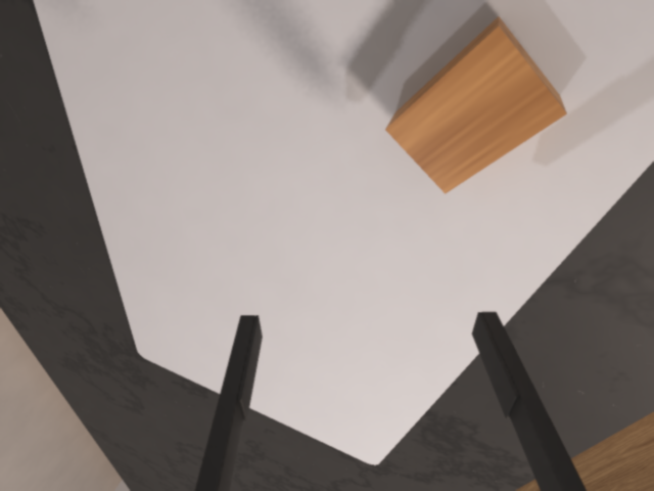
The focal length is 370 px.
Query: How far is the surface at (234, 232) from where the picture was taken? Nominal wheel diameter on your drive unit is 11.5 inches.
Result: About 9.4 inches.
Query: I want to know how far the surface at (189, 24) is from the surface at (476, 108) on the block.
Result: About 5.1 inches.
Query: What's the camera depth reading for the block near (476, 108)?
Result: About 5 inches.
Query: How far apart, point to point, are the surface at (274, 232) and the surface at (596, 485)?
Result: About 84 inches.
